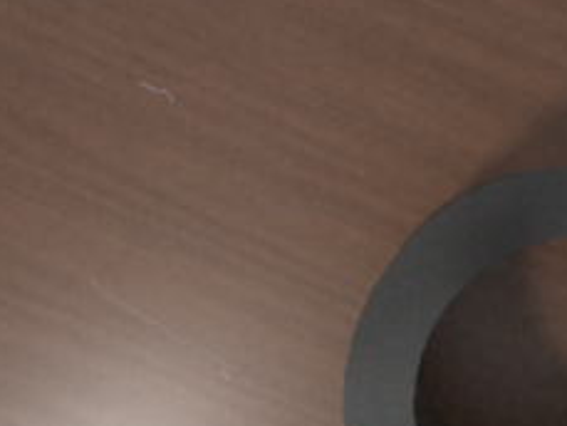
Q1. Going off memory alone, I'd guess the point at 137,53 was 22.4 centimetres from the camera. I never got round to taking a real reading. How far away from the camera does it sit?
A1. Approximately 21.2 centimetres.

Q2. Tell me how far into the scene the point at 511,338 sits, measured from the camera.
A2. Approximately 18.9 centimetres.

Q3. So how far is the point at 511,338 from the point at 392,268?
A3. Approximately 6.3 centimetres.

